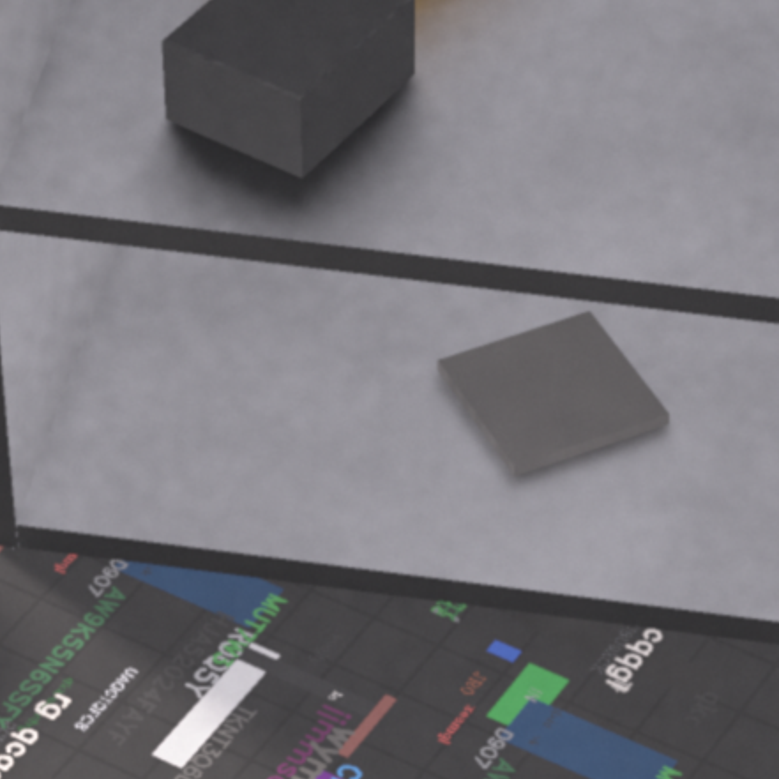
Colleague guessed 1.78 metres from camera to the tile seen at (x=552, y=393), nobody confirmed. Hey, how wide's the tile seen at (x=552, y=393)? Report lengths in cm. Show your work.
Distance ~ 159.9 cm
Edges: (474, 418), (630, 366)
Size in the image = sqrt((630 - 474)**2 + (418 - 366)**2) = 164 px
Focal length ~ 4410 px
Physical size = distance * size in the image / focal length = 159.9 * 164 / 4410 = 5.9 cm
